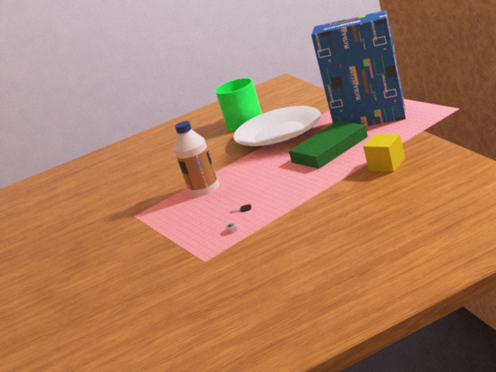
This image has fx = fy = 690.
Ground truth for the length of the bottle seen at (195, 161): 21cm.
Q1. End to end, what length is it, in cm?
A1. 21cm.

